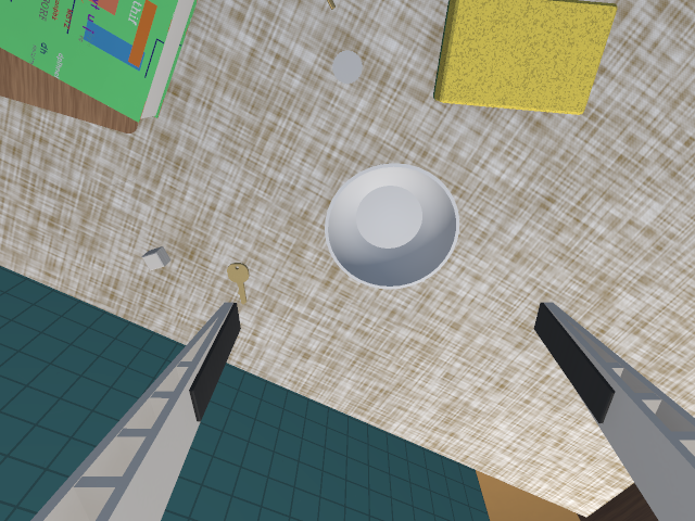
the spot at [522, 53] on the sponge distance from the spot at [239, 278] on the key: 32cm.
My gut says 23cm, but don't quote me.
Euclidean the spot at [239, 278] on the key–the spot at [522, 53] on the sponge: 32cm.
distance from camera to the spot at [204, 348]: 9.7cm.
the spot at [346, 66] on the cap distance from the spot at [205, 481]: 55cm.
